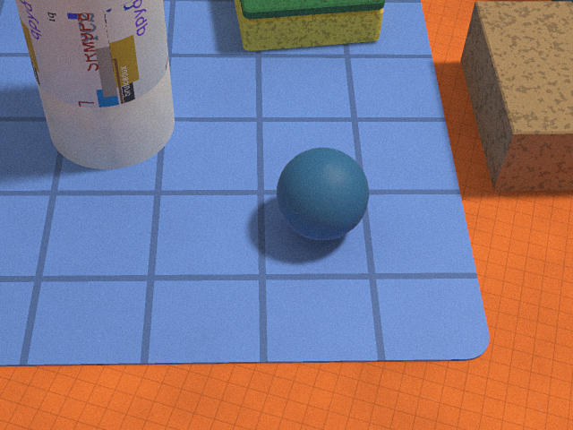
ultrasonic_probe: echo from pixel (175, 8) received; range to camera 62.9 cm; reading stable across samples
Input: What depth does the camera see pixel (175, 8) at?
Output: The depth at pixel (175, 8) is 62.9 cm.
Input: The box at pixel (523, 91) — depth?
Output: The camera is separated from the box at pixel (523, 91) by 51.2 cm.
